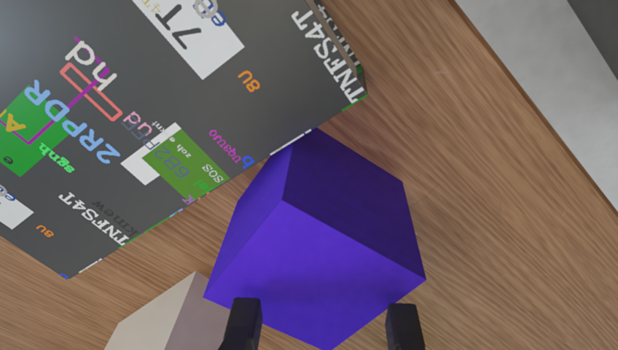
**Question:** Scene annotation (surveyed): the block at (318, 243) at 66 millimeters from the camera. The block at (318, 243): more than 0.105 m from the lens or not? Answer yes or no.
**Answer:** no

